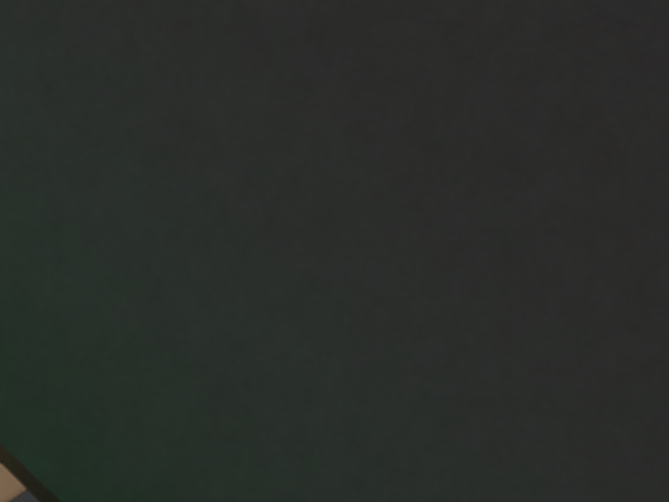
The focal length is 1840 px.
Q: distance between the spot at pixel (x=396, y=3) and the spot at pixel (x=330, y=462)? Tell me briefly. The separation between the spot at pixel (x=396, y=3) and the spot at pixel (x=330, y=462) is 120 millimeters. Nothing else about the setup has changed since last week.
Straight line: 120 millimeters.
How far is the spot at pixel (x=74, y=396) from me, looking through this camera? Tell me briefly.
The camera is 457 millimeters from the spot at pixel (x=74, y=396).
